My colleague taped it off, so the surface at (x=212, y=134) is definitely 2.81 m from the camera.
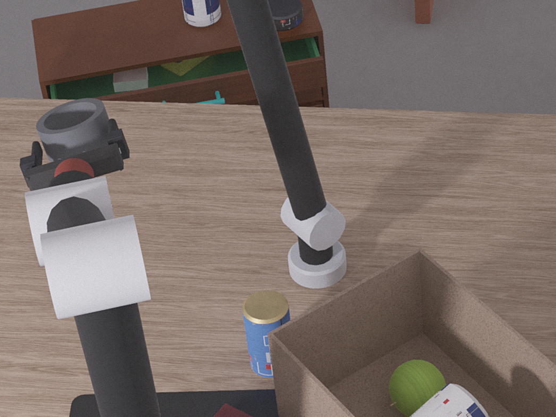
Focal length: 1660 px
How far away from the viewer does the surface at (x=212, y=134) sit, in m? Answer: 2.81 m
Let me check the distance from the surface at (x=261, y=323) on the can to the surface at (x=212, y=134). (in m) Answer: Around 0.58 m
